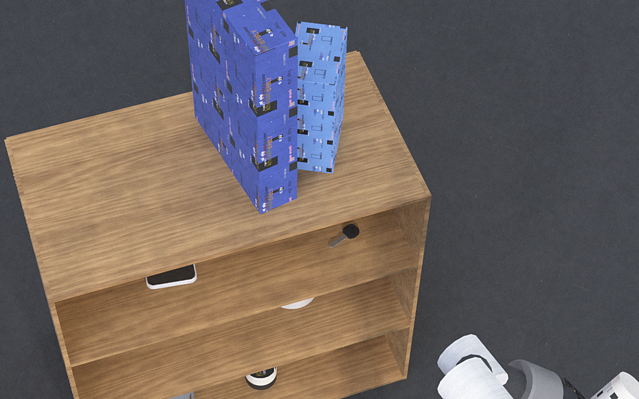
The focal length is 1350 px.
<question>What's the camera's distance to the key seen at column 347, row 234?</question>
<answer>6.2 feet</answer>
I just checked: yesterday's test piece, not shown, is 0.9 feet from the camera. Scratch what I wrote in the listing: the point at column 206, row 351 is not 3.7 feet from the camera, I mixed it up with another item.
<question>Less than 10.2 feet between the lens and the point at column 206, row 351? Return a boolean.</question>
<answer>true</answer>
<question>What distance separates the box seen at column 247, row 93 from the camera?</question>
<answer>5.2 feet</answer>
